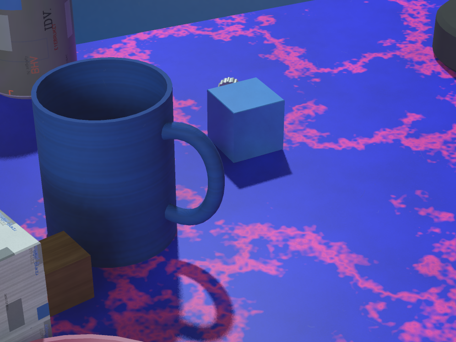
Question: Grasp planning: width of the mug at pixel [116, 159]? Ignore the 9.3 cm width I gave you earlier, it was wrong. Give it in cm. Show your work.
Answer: Depth: about 58.9 cm
Edges: (40, 170), (216, 149)
Size in the image = sqrt((216 - 40)^2 + (170 - 149)^2) = 177 px
Focal length: about 1020 px
Physical size = depth * size in the image / focal length = 58.9 * 177 / 1020 = 10.2 cm
